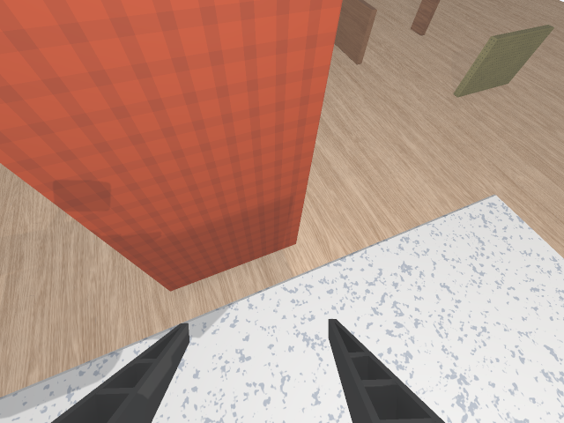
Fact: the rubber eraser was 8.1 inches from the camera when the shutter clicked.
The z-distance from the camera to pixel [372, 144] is 58.7 inches.
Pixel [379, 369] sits 3.2 inches from the camera.
